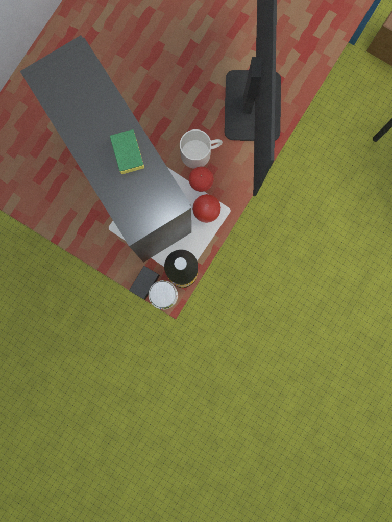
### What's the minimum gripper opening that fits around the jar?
0.08 m.

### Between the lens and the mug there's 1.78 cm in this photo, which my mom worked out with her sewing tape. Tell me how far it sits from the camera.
That 1.78 cm doesn't fit this picture. I'd estimate 1.78 m.

